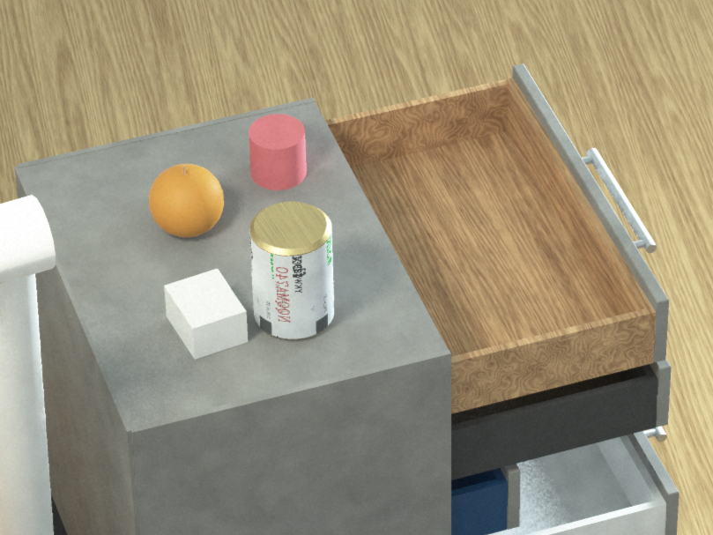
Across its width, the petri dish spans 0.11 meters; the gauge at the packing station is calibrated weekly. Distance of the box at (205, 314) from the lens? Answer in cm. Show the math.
Actual span ≈ 6.8 cm
Edge pixels: (172, 324), (240, 302)
Apparent span = √((240 − 172)² + (324 − 302)²) = 71 px
Focal length ≈ 3510 px
Distance = focal length × actual span ÷ apparent span = 3510 × 6.8 ÷ 71 = 336.2 cm
